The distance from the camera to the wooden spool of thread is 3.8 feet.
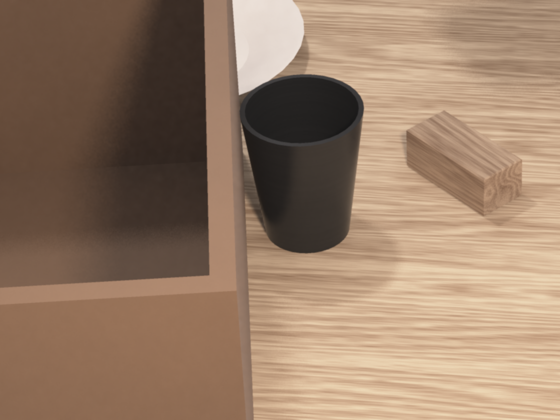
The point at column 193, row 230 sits 4.7 feet from the camera.
